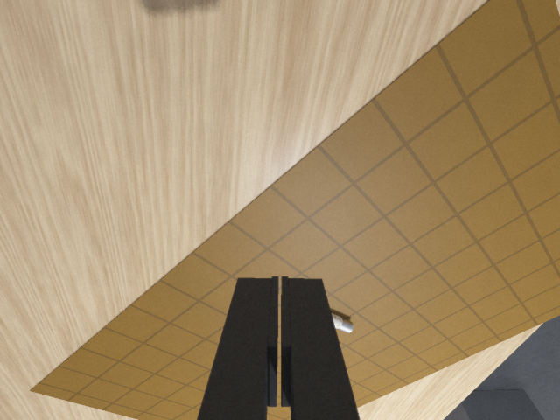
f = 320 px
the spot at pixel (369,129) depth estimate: 0.182 m
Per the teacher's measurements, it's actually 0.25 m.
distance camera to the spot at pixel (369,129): 0.25 m
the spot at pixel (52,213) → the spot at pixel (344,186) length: 0.252 m
